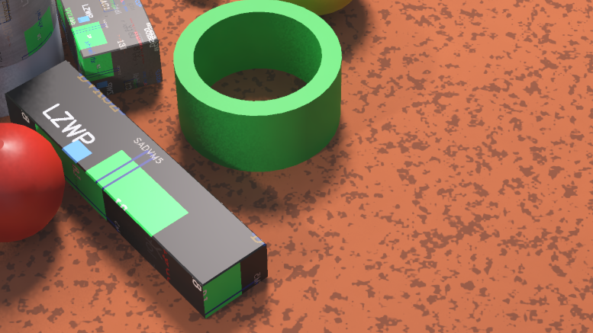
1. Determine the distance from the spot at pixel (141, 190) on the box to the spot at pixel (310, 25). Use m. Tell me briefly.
Just about 0.15 meters.
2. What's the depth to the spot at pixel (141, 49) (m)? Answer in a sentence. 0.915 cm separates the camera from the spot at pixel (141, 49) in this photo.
It looks closer to 0.915 meters, so I'd double-check that 0.915 cm.
